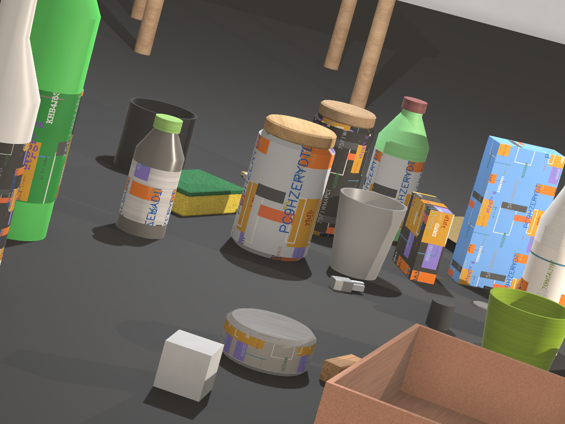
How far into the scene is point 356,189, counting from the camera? 2.15m.
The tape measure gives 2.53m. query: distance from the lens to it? 2.53m.
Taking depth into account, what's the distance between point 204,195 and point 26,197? 0.41m.
